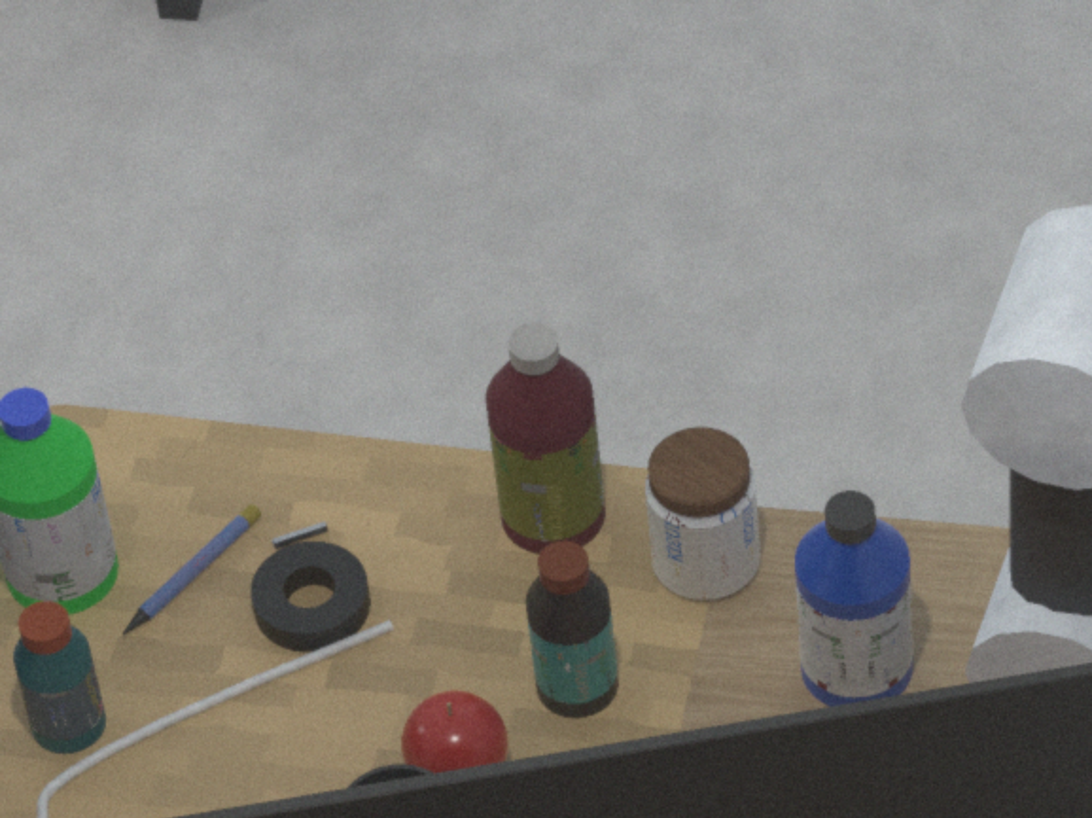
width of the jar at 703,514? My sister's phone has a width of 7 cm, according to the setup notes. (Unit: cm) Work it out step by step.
Depth ≈ 316.3 cm
Opposite edges: (647, 518), (755, 508)
Span in the image = √((755 - 647)² + (518 - 508)²) = 108 px
Focal length ≈ 5230 px
True span = depth · span in the image / focal length = 316.3 · 108 / 5230 = 6.5 cm
